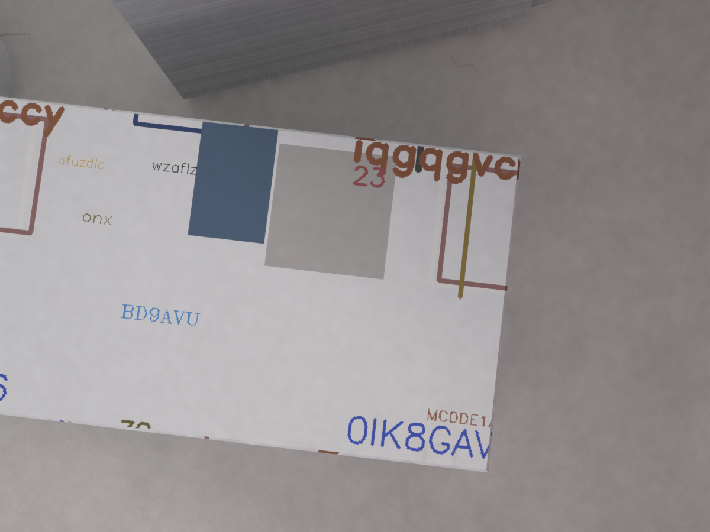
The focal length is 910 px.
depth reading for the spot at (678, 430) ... 355 mm.
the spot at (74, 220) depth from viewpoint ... 271 mm.
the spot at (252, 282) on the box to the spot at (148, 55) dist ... 145 mm.
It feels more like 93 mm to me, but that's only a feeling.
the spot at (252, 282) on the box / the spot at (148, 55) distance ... 145 mm.
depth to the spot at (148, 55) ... 369 mm.
